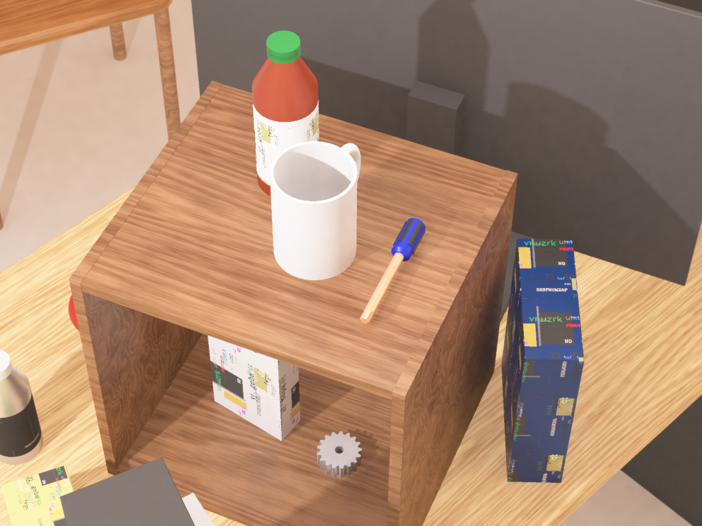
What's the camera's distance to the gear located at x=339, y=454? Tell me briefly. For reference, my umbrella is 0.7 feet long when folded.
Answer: About 5.5 feet.
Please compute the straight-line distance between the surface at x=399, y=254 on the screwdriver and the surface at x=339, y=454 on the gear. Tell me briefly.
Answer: Looks like 1 foot.
